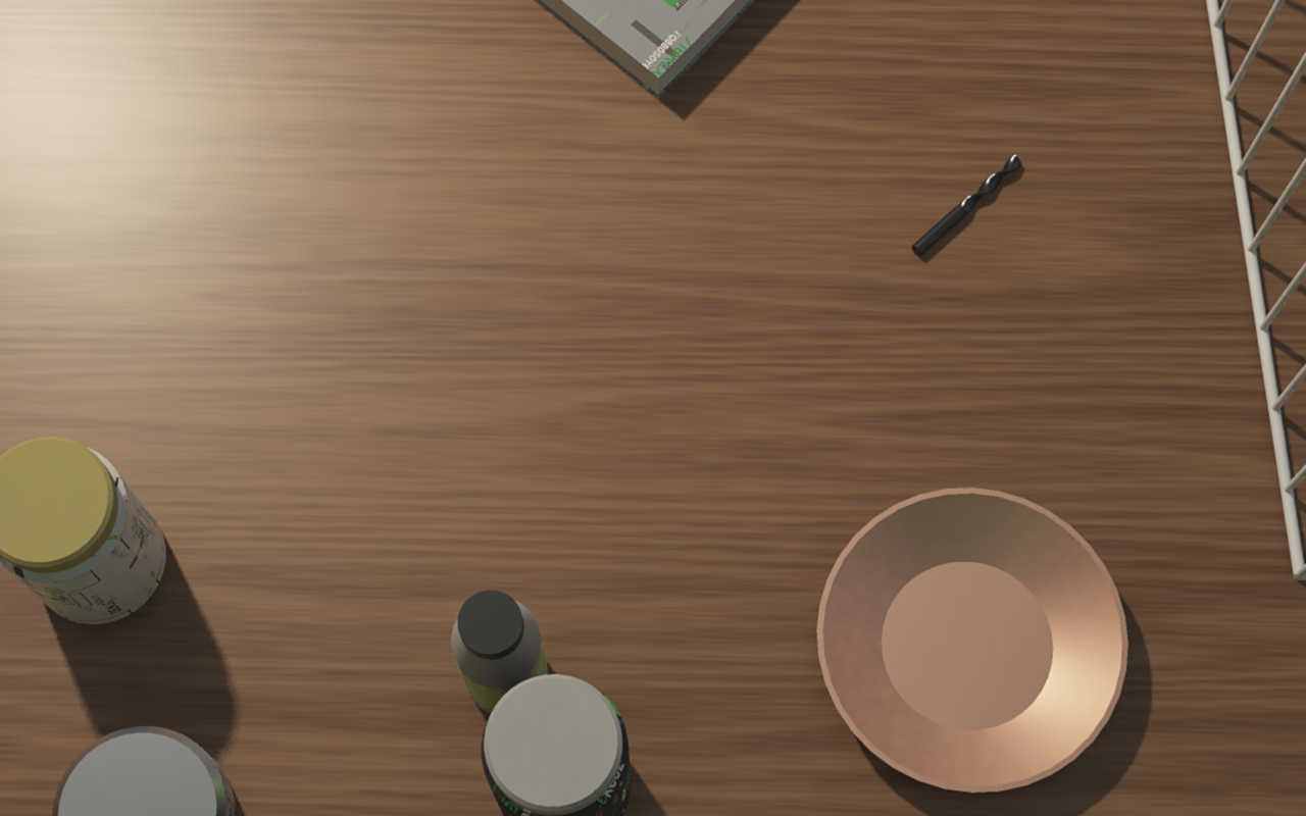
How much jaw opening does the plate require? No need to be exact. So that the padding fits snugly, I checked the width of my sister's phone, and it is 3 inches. 6 inches.
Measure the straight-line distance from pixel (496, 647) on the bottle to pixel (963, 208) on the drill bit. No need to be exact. 15 inches.
